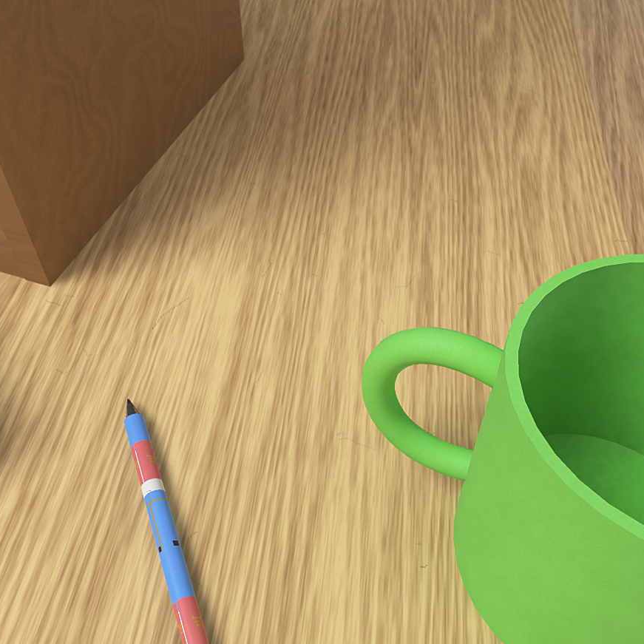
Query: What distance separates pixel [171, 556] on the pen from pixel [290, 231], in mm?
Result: About 160 mm.
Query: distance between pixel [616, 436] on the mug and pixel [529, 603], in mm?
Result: They're about 85 mm apart.
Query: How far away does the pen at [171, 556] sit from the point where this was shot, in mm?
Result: About 216 mm from the camera.
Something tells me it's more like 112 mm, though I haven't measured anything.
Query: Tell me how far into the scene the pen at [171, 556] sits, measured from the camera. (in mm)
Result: That's 216 mm.
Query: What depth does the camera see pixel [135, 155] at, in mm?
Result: I'd say 339 mm.
